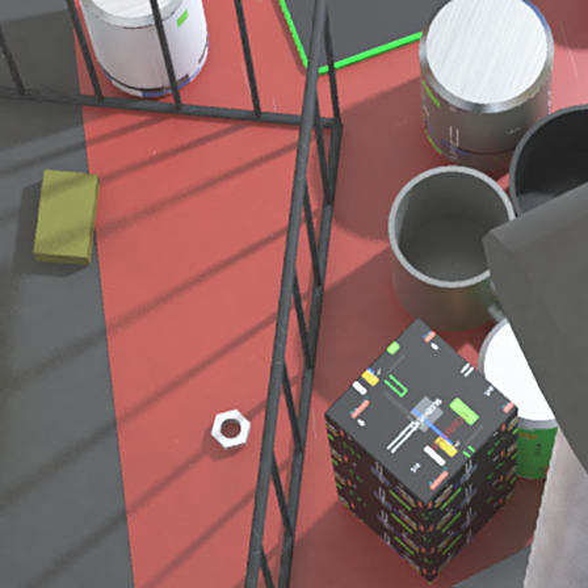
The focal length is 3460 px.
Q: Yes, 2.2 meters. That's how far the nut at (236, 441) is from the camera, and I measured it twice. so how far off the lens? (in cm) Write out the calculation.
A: Distance from the camera = 220.0 cm (as stated)
There's nothing to calculate: the depth is 220.0 cm.
